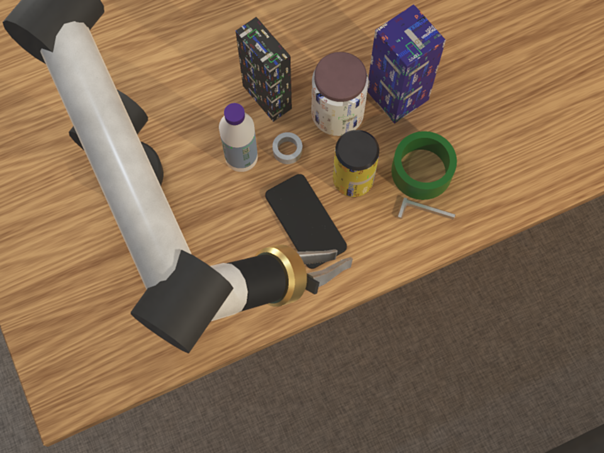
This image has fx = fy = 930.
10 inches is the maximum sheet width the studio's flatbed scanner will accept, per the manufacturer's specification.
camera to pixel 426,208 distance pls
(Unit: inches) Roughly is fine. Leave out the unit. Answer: 58
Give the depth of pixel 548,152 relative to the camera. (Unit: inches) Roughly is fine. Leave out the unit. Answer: 60
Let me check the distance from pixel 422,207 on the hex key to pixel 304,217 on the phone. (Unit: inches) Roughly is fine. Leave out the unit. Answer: 7
